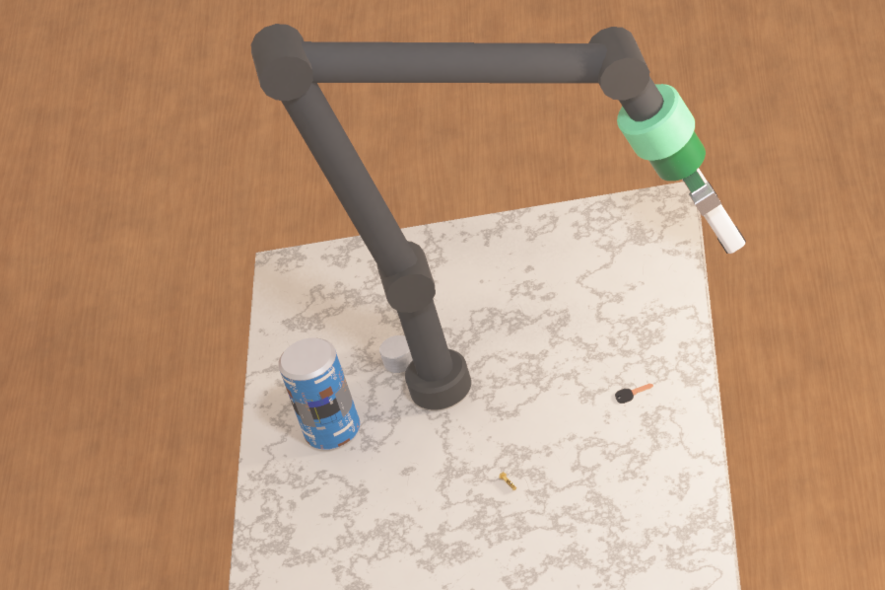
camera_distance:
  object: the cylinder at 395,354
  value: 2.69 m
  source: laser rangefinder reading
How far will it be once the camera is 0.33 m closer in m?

2.36 m

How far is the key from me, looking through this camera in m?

2.62 m

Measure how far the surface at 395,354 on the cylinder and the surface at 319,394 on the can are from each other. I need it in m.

0.13 m

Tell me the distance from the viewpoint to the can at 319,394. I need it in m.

2.58 m

